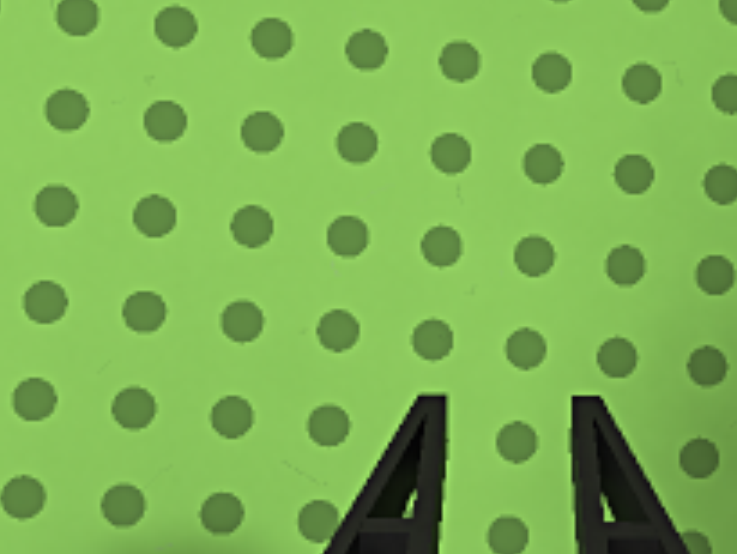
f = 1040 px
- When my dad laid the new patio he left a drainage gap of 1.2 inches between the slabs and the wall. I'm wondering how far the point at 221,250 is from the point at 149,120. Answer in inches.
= 1.7
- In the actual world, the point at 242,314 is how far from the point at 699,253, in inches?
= 5.4
